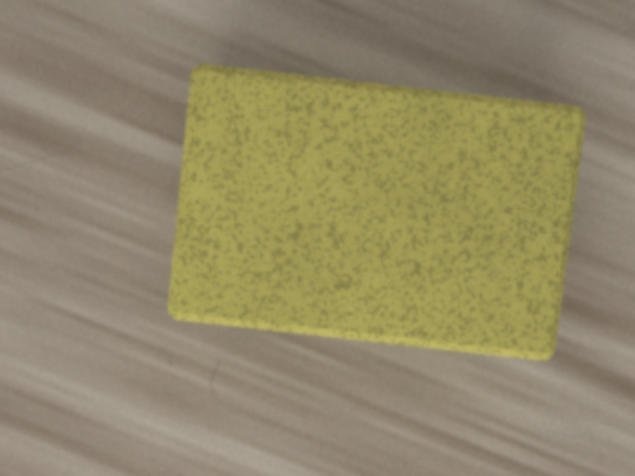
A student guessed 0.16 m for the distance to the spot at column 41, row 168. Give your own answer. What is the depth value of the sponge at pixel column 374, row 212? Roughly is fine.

About 0.16 m

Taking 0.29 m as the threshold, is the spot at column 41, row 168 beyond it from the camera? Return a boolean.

False

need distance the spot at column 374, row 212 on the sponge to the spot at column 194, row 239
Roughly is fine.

About 0.04 m

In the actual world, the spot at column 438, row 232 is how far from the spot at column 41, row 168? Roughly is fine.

About 0.11 m

